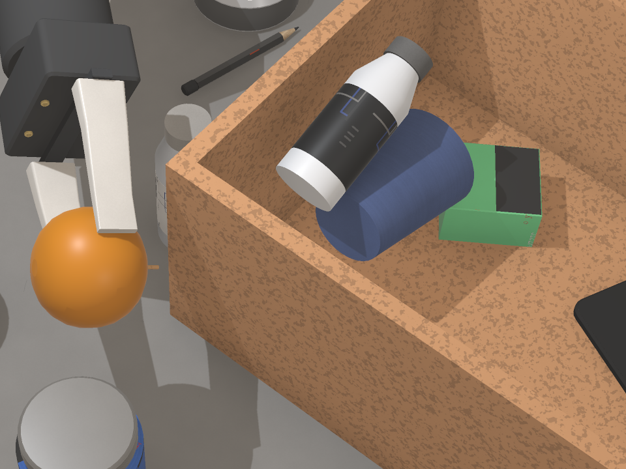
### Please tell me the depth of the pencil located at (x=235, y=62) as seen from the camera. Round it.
Approximately 111 centimeters.

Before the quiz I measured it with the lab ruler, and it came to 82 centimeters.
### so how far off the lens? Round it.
82 centimeters.

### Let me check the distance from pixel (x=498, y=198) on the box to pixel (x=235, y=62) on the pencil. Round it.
Approximately 17 centimeters.

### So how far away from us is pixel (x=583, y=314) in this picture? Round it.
Approximately 74 centimeters.

